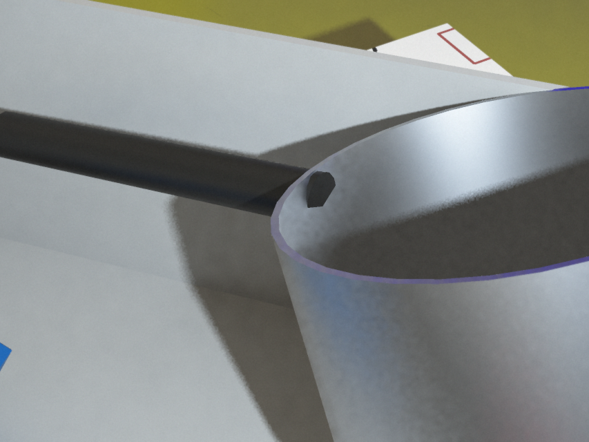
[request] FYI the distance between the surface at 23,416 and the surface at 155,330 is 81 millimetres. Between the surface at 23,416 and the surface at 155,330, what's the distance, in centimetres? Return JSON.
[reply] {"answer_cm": 8.1}
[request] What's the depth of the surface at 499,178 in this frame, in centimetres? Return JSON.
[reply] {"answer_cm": 48.8}
